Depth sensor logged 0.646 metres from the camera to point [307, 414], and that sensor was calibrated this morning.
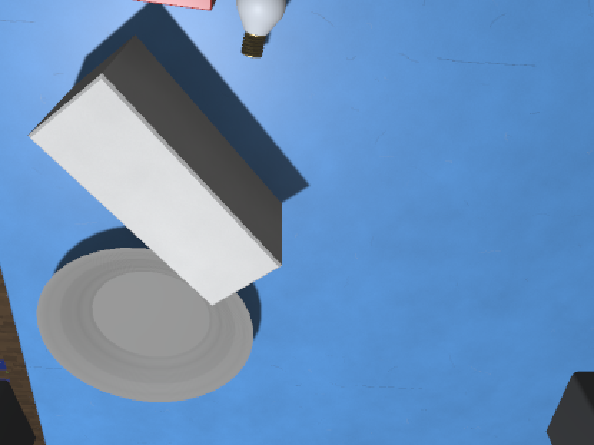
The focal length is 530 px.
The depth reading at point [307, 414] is 0.646 metres.
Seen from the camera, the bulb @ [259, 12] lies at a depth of 0.352 metres.
